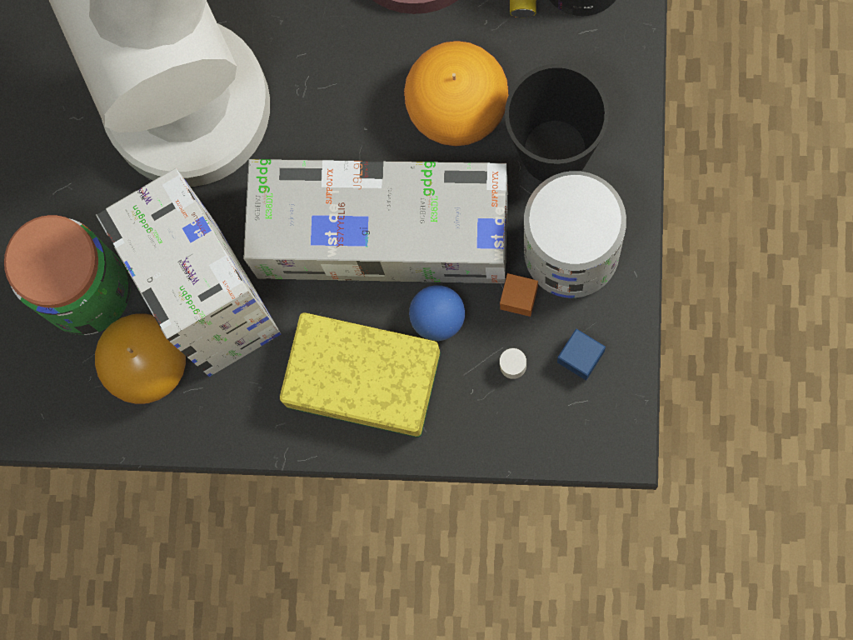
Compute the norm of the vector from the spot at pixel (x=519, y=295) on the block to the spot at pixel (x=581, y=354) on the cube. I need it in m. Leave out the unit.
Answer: 0.07
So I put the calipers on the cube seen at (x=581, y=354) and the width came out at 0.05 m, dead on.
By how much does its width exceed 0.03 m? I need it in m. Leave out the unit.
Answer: 0.02
